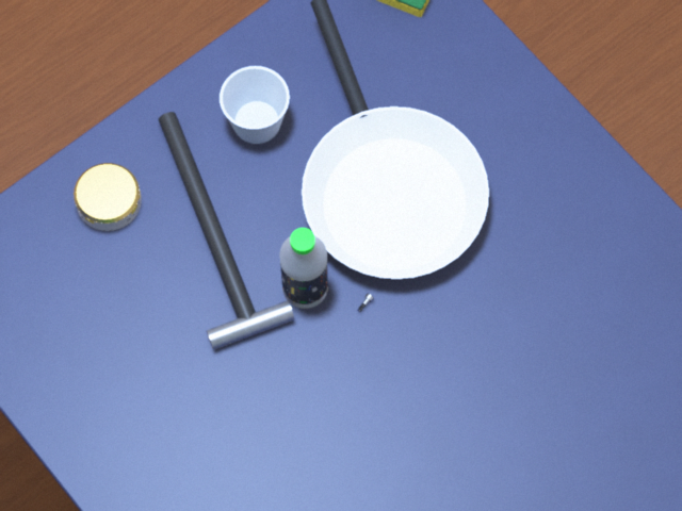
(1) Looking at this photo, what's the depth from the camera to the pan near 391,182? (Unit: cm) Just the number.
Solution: 266
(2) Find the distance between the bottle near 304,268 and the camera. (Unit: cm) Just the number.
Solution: 249
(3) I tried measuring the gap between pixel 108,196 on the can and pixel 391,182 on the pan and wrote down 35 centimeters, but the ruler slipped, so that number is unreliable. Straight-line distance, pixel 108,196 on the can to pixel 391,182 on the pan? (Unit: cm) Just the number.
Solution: 37
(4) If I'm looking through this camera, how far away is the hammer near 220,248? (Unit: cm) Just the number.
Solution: 260
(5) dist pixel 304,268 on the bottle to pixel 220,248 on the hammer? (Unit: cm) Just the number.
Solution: 16
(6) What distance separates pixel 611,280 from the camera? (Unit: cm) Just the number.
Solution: 261
